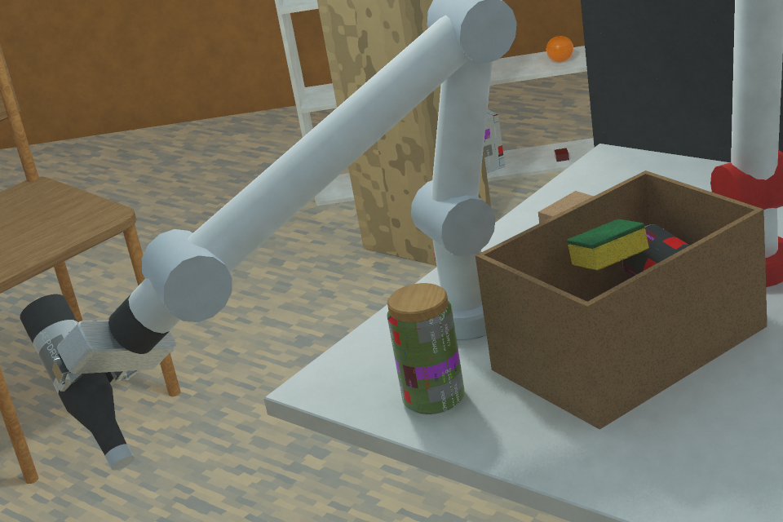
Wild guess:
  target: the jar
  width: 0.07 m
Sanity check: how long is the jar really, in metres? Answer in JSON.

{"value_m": 0.16}

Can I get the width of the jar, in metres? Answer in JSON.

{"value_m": 0.08}

